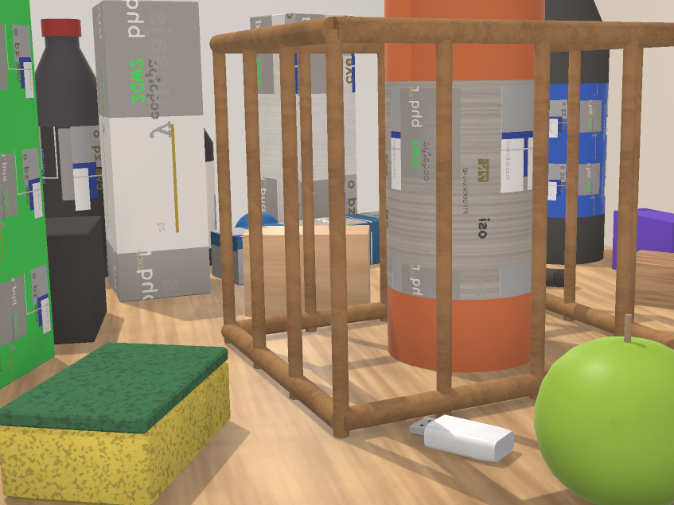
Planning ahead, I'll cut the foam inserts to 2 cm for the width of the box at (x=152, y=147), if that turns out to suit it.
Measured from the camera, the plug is 38 cm away.
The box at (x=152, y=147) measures 7 cm across.
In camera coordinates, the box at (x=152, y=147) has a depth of 65 cm.
